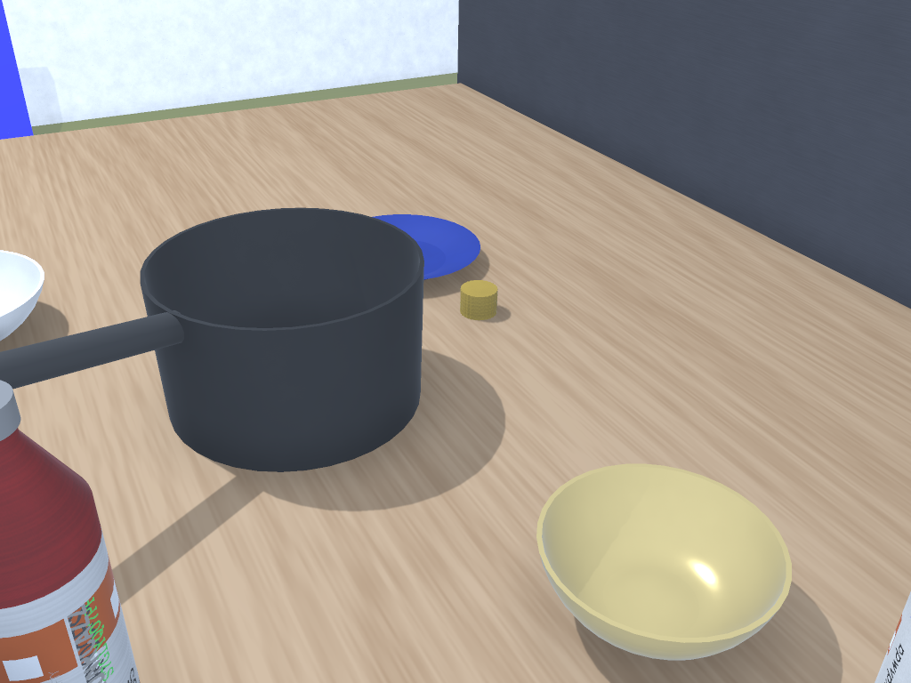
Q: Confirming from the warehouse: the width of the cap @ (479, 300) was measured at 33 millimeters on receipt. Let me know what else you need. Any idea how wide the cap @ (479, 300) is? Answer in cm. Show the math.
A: Physical size ≈ 3.3 cm (your figure)
No estimate is needed, so the answer is 3.3 cm.
